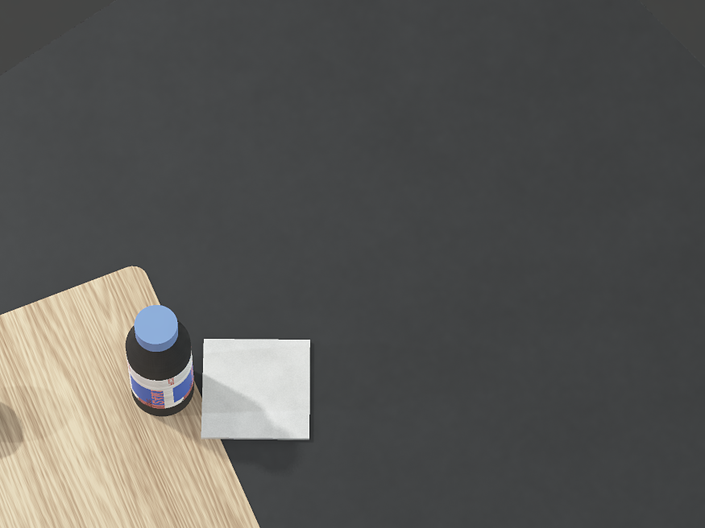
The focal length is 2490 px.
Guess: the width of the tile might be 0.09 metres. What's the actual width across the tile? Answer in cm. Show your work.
Depth ~ 181.7 cm
Endpoints: (202, 388), (309, 389)
Apparent size = sqrt((309 - 202)**2 + (389 - 388)**2) = 107 px
Actual size = depth * apparent size / focal length = 181.7 * 107 / 2490 = 7.8 cm
